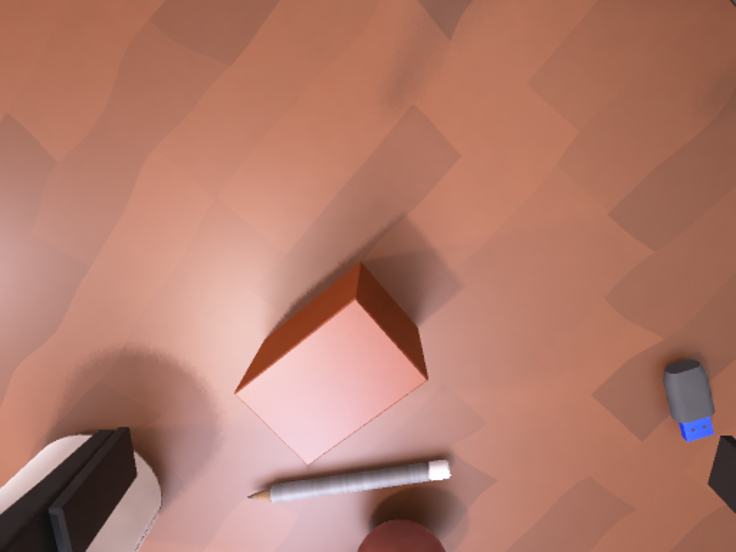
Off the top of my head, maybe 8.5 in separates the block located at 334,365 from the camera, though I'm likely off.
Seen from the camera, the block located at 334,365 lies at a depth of 6.4 in.
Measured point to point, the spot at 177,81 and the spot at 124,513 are 7.3 in apart.
